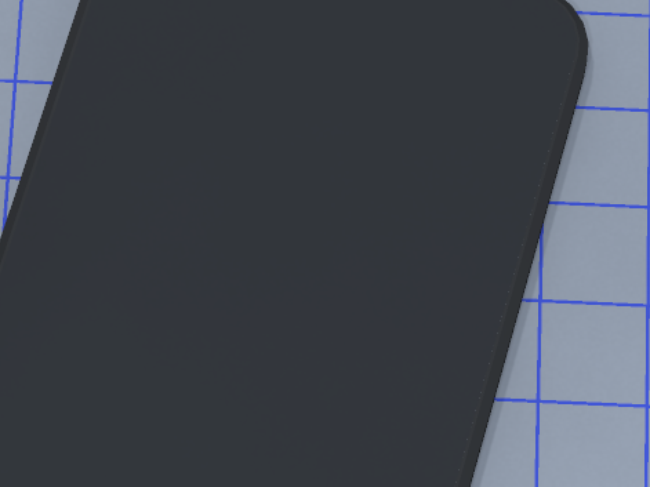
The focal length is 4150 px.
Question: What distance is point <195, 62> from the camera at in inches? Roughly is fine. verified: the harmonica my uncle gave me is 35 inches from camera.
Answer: Roughly 25 inches from the viewpoint.

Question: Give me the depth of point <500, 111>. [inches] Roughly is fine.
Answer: Around 25 inches.

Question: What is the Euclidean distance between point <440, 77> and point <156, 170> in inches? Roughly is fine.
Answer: ~2 inches

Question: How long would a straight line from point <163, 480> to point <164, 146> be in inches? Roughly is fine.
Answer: I'd say 2 inches.

